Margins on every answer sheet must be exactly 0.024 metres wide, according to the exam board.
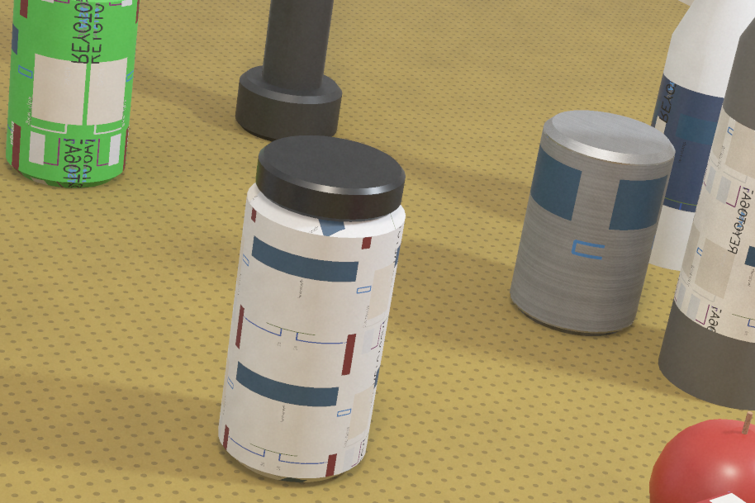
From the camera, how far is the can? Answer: 0.888 metres or so.
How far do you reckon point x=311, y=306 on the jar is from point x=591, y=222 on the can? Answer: My estimate is 0.244 metres.
